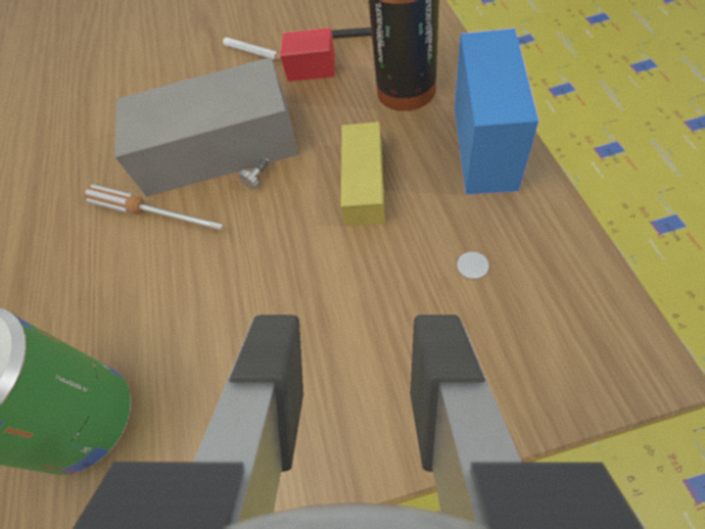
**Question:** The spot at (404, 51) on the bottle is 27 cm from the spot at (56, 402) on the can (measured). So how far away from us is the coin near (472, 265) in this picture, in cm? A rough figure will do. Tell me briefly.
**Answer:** It's 27 cm away.

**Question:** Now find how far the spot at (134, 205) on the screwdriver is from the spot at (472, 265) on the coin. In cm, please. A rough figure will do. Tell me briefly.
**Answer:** 22 cm

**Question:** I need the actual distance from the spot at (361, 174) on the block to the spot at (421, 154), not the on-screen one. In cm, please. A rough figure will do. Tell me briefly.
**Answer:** Straight line: 6 cm.

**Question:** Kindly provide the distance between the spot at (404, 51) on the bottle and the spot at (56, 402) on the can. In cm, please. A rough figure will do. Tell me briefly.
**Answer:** The answer is 27 cm.

